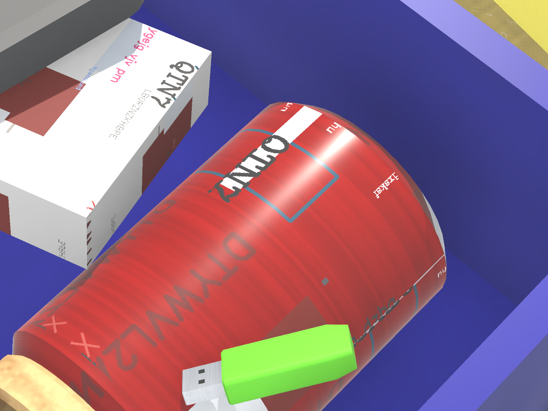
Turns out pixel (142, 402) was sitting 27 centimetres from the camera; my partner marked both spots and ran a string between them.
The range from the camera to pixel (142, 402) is 27 centimetres.
